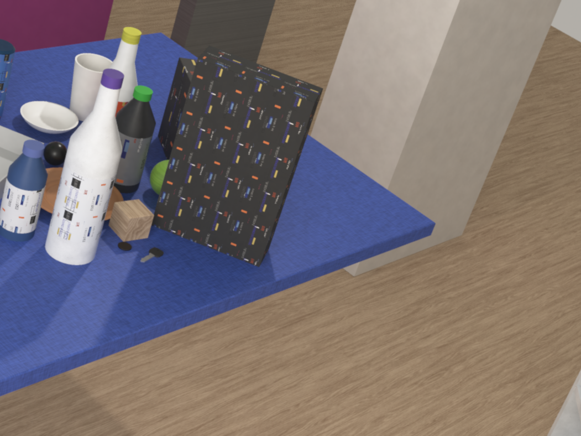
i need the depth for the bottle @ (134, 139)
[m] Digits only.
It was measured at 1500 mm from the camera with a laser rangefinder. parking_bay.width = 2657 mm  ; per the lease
1.5

